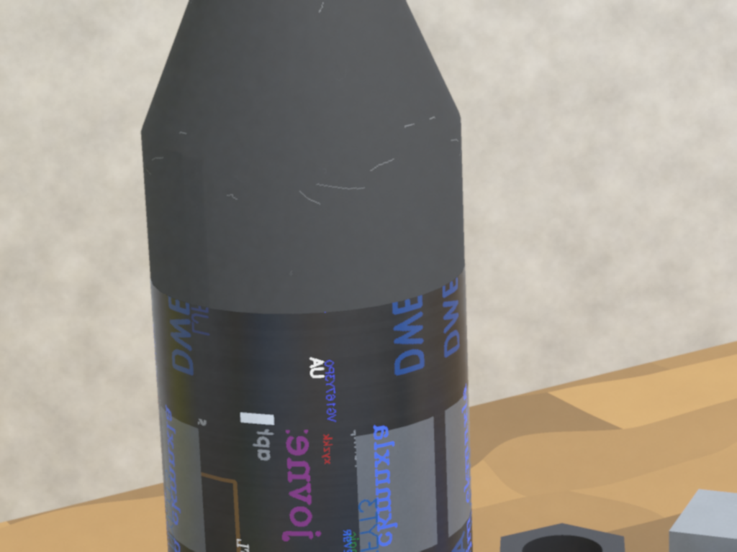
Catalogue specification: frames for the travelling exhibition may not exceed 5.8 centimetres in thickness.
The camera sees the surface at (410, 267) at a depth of 53.9 centimetres.
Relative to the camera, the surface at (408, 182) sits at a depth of 53.3 centimetres.
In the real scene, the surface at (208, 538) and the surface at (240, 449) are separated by 2.7 centimetres, point to point.
